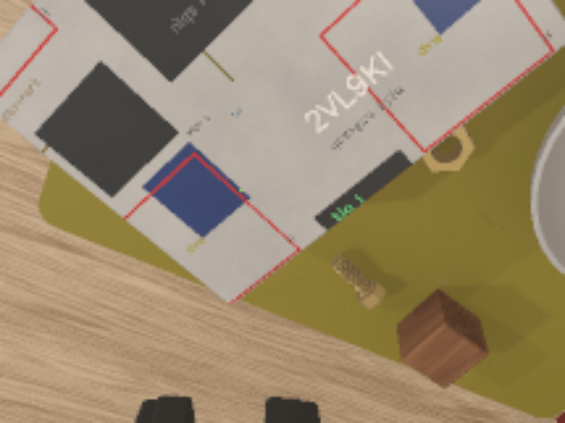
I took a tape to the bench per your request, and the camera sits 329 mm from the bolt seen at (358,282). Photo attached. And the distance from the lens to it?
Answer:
329 mm
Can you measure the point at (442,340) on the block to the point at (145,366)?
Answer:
approximately 148 mm
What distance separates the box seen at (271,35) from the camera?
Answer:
approximately 222 mm
